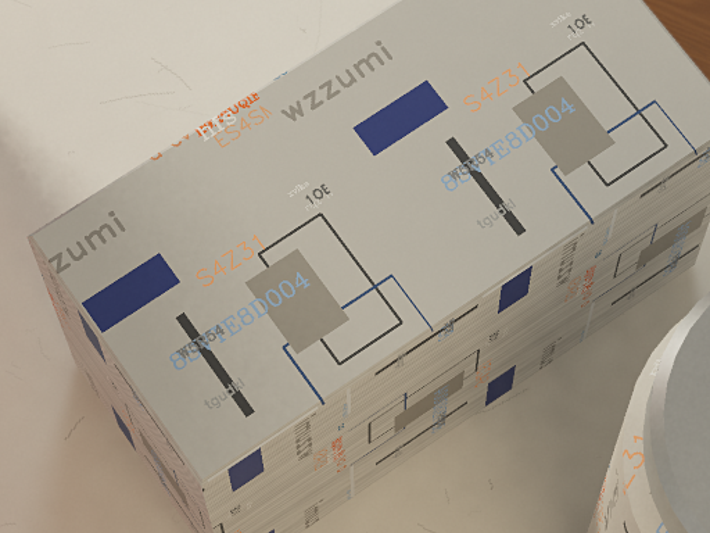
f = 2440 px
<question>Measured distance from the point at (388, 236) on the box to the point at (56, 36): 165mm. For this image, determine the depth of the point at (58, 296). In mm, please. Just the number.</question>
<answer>575</answer>
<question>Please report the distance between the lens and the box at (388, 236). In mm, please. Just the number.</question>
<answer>556</answer>
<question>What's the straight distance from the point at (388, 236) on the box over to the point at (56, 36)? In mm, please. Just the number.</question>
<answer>165</answer>
